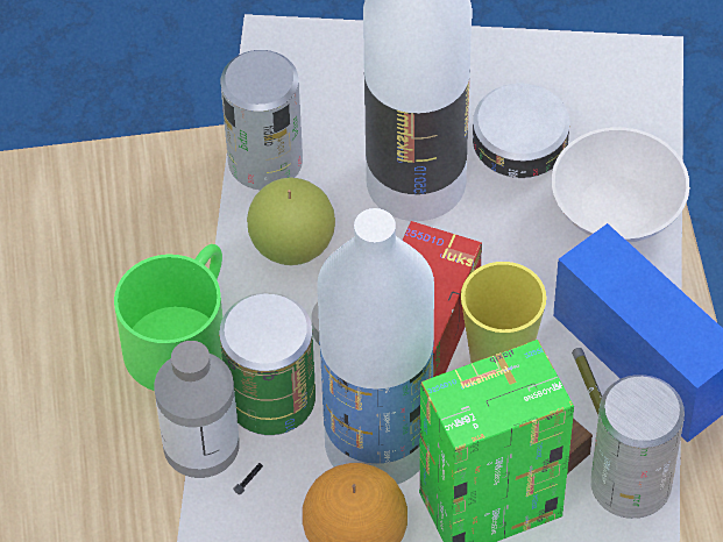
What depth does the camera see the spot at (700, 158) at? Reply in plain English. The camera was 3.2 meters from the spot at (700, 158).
The camera is separated from the spot at (700, 158) by 3.2 meters.
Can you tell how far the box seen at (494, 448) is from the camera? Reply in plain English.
Measured from the camera, the box seen at (494, 448) is 1.85 meters away.
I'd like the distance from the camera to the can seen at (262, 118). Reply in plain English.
The camera sees the can seen at (262, 118) at a depth of 2.07 meters.
